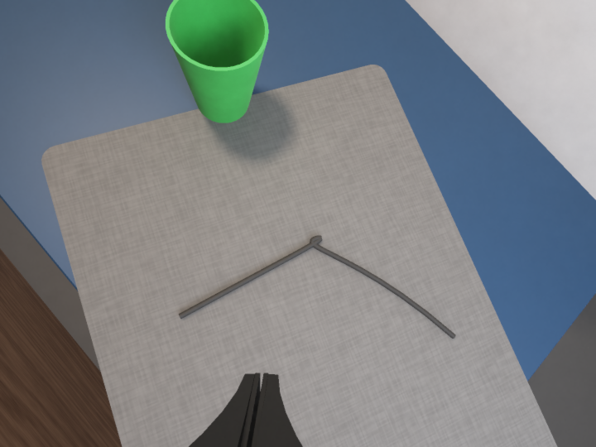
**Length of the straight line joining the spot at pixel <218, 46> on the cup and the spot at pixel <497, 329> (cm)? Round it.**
43 cm

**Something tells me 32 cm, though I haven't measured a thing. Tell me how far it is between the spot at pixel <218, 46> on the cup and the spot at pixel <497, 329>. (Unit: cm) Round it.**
43 cm

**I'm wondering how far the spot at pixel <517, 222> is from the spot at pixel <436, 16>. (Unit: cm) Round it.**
43 cm

